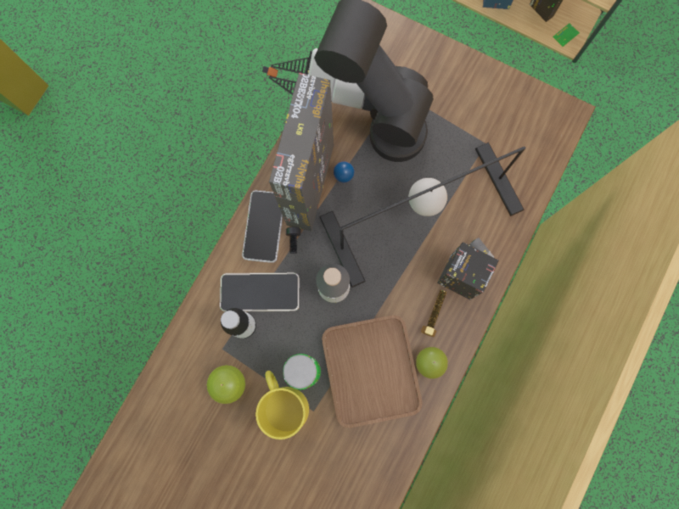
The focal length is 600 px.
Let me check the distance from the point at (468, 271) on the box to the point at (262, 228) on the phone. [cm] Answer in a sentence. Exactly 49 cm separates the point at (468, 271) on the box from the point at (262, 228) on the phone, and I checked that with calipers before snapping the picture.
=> I get 49 centimeters.
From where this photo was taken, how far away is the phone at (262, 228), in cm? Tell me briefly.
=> 142.9 centimeters from the camera.
